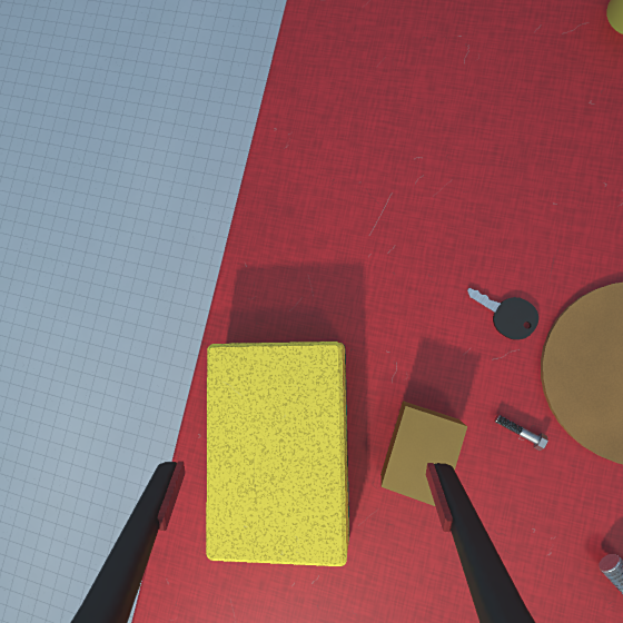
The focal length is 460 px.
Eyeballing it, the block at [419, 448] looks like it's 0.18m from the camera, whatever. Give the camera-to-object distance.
0.233m
